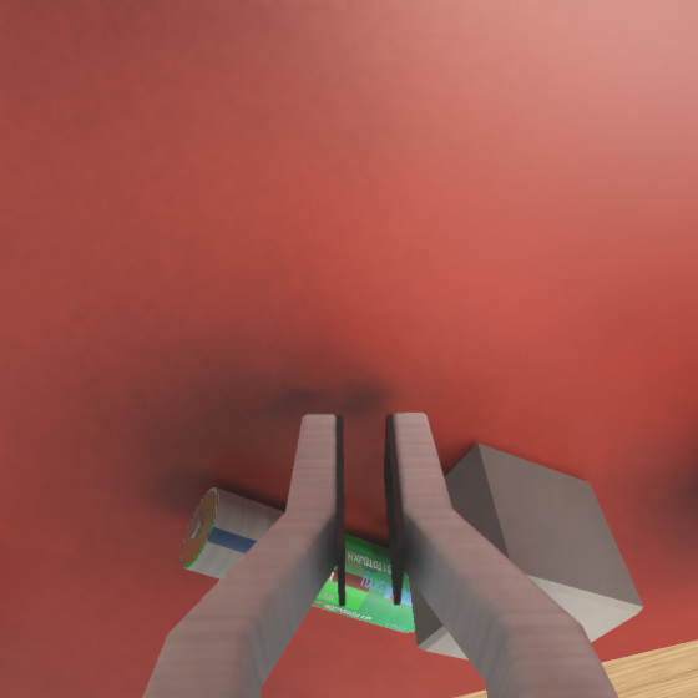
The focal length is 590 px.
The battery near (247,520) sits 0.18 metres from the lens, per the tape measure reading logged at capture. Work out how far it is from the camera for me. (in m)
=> 0.18 metres
